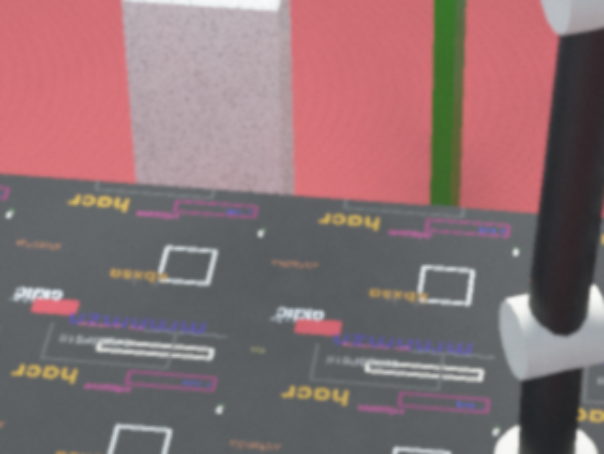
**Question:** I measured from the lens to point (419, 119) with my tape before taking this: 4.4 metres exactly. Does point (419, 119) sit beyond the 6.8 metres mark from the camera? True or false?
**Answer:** false

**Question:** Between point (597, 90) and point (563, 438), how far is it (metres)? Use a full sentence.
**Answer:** The Euclidean distance from point (563, 438) to point (597, 90) measures 0.4 metres.

